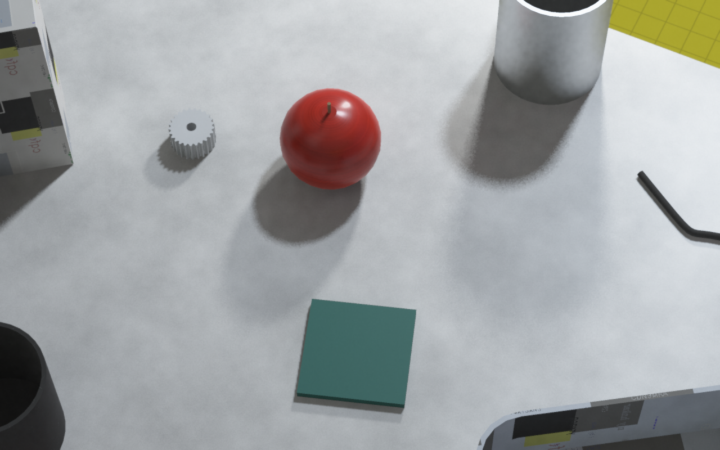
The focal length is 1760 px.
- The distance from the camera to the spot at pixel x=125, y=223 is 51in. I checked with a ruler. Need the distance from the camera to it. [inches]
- 51in
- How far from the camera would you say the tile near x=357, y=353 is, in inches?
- 48.4in
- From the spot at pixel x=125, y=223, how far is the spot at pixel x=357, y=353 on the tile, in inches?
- 8in
